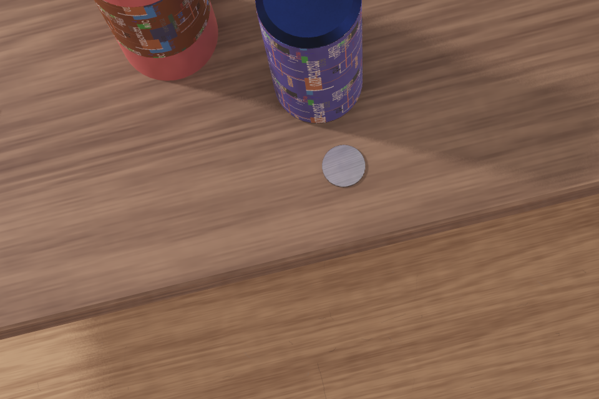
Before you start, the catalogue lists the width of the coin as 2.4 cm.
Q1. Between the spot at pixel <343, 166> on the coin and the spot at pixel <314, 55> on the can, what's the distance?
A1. About 11.5 cm.

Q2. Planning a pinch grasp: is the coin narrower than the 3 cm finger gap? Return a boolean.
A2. True

